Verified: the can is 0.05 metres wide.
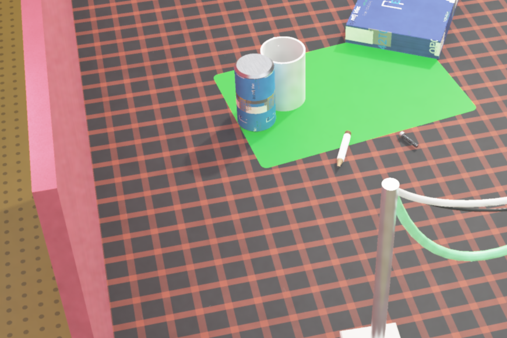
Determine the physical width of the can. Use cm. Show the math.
Physical size = 5.0 cm (from the question)
No estimate is needed, so the answer is 5.0 cm.
